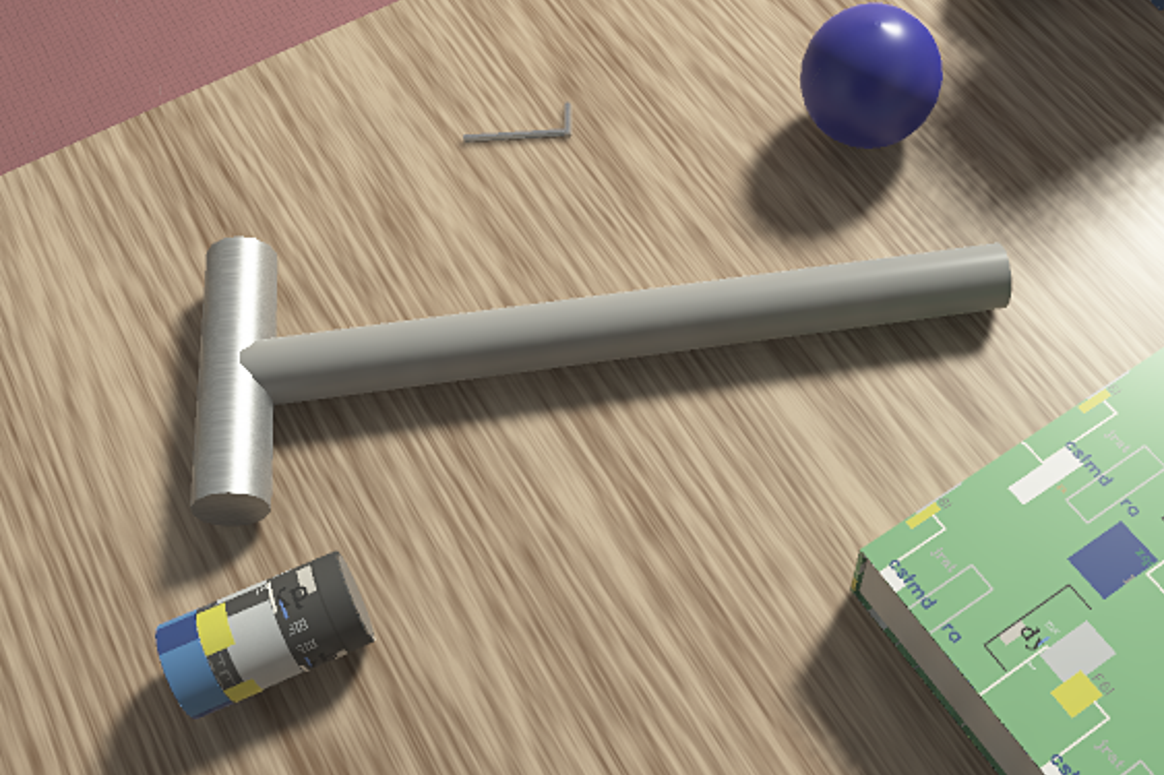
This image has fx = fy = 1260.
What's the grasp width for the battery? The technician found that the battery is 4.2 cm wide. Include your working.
Physical size = 4.2 cm (your figure)
No estimate is needed, so the answer is 4.2 cm.
